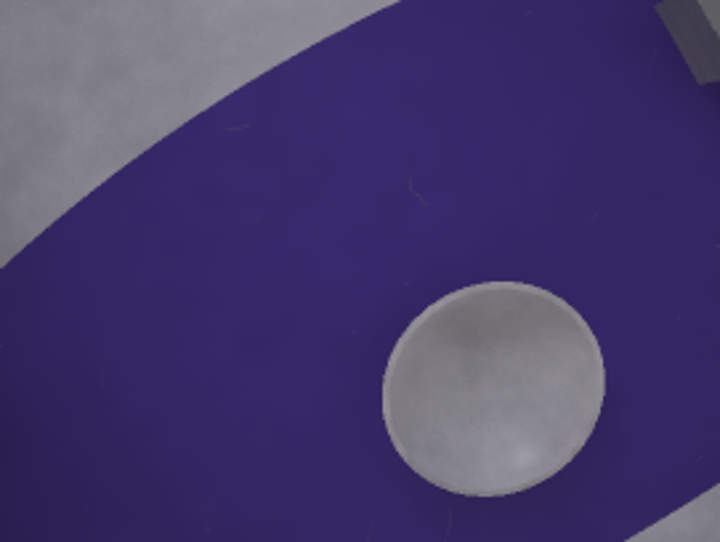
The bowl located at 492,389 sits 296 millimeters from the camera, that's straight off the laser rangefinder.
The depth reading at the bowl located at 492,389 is 296 millimeters.
